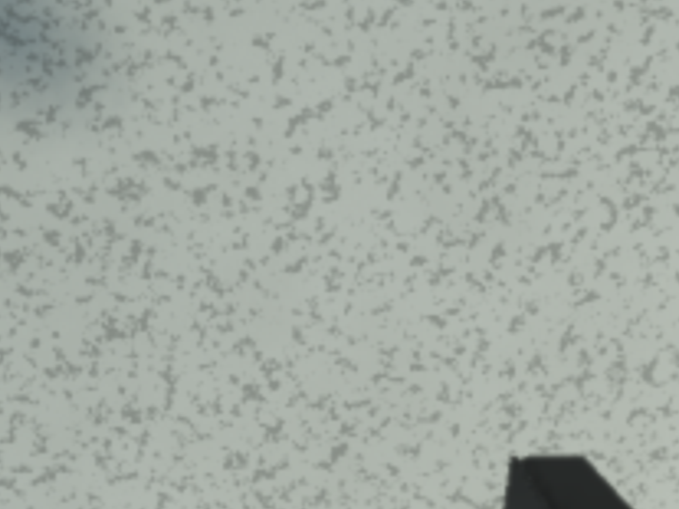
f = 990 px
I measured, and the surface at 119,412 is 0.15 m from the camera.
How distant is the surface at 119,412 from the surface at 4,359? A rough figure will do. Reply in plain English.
It comes to 0.02 m.
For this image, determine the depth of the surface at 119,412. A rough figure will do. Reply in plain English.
That's 0.15 m.
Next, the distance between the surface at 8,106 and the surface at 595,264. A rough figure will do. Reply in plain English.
I get 0.09 m.
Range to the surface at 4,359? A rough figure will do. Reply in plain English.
That's 0.14 m.
